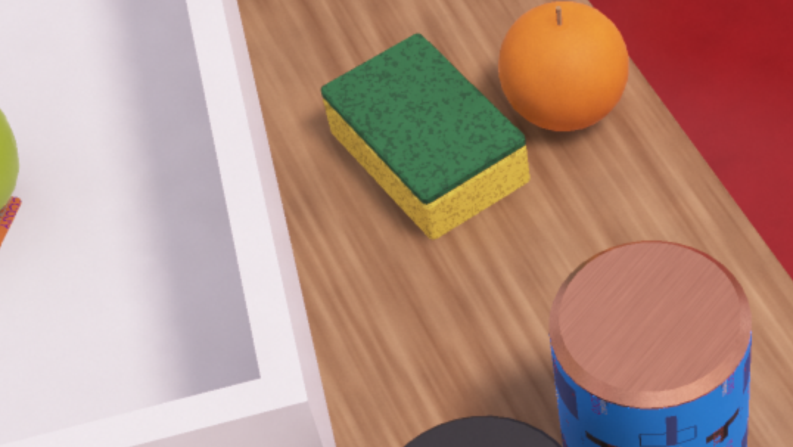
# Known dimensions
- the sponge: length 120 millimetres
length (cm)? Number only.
12
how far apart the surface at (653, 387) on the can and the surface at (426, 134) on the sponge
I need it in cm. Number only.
29.7
